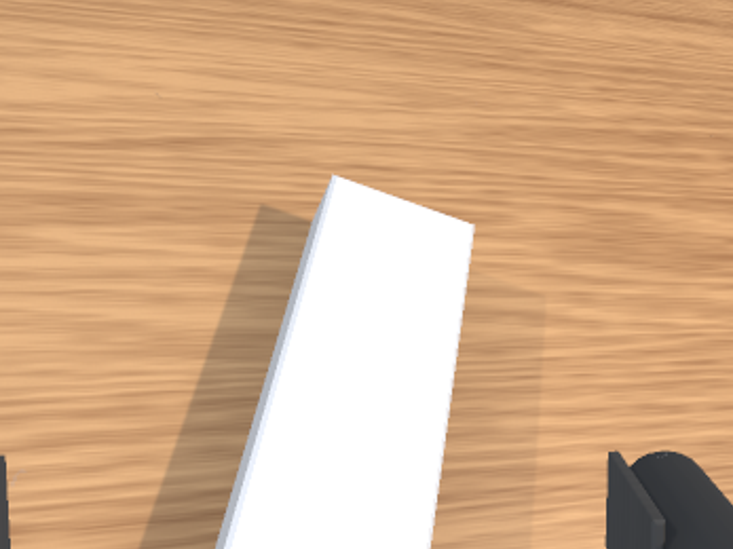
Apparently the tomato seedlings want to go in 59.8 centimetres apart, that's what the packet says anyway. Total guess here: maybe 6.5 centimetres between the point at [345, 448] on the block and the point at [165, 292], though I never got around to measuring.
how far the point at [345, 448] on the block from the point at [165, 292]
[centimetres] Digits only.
7.3
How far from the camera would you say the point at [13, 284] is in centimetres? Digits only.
24.4
